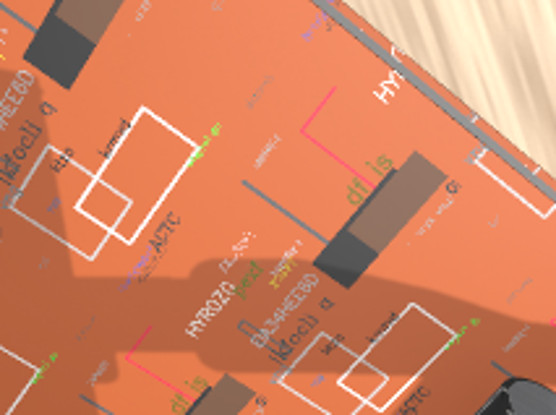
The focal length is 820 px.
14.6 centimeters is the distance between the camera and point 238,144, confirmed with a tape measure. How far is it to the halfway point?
7.3 centimeters

